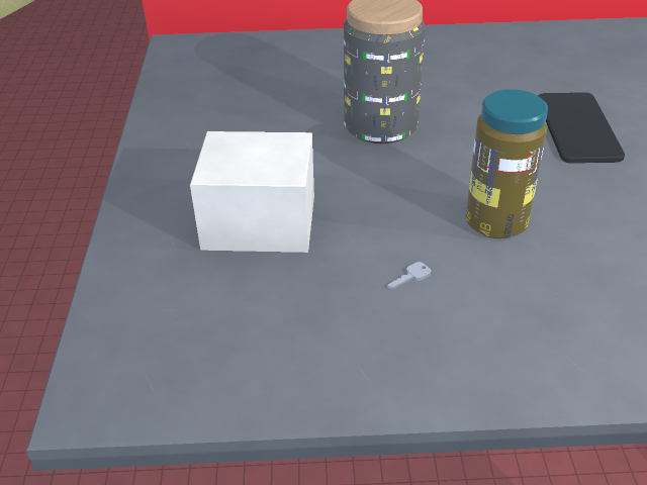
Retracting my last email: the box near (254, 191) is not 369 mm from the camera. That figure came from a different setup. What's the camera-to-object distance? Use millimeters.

688

